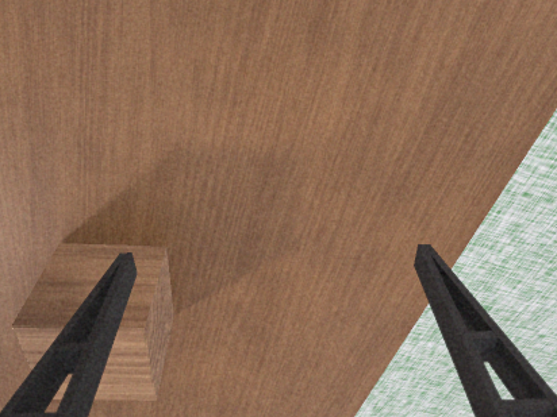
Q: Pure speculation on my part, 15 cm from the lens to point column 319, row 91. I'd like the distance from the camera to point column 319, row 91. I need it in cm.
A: 18 cm
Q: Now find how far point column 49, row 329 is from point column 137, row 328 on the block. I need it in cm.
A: 4 cm
